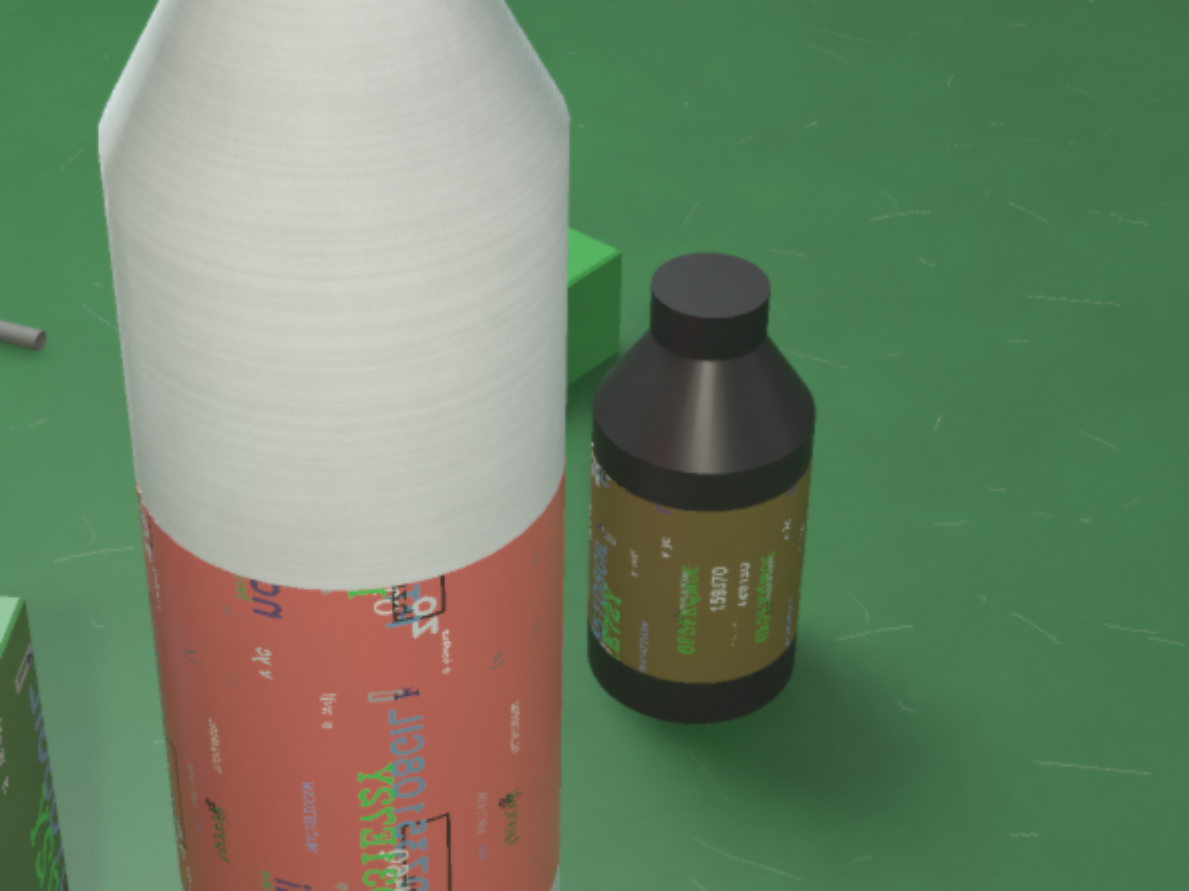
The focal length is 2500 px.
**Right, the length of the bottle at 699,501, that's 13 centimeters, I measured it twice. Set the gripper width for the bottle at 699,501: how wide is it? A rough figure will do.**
6 centimeters

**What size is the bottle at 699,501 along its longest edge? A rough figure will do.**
13 centimeters

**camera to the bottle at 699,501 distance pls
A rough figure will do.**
63 centimeters

